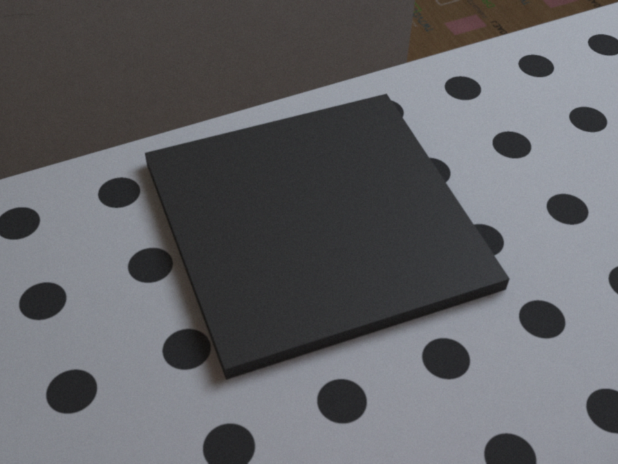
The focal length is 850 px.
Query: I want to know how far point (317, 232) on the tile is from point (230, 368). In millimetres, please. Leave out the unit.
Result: 54
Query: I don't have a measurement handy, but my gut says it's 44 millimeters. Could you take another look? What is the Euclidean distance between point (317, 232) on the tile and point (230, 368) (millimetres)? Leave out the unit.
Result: 54
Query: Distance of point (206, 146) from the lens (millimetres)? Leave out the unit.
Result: 288
